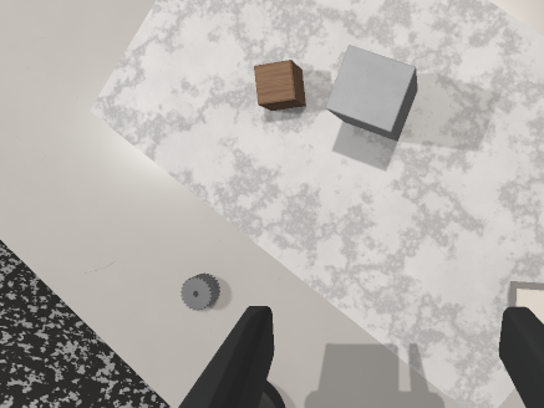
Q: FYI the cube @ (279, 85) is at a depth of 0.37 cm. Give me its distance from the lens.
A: That 0.37 cm doesn't fit this picture. I'd estimate 0.367 m.
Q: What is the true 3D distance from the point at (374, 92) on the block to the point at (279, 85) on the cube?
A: 0.102 m
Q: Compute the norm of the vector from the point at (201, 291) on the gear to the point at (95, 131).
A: 0.211 m
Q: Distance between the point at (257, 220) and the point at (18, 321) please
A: 0.399 m
